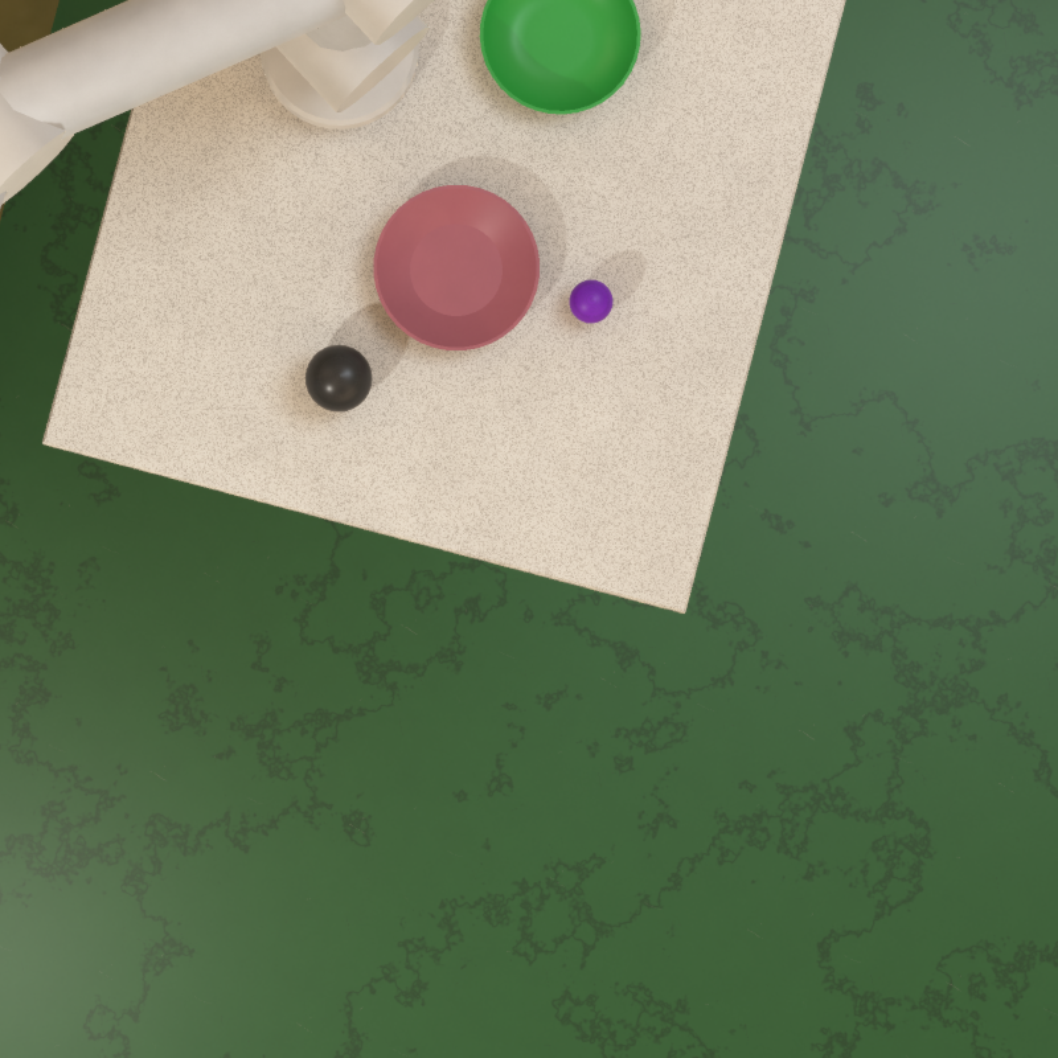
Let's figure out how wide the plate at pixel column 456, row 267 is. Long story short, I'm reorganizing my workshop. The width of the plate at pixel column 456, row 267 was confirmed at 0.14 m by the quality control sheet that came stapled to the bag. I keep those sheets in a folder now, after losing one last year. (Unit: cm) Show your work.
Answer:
Real span = 14.0 cm (given)
So the width is 14.0 cm.
